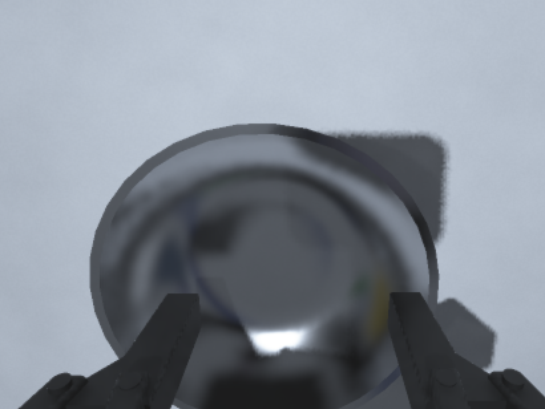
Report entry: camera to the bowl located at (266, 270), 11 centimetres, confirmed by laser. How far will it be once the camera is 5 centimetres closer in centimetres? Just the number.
6

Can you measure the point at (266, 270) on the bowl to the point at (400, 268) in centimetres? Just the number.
3.6

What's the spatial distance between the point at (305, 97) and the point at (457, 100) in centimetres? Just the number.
3.8

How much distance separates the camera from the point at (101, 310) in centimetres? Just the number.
9.7

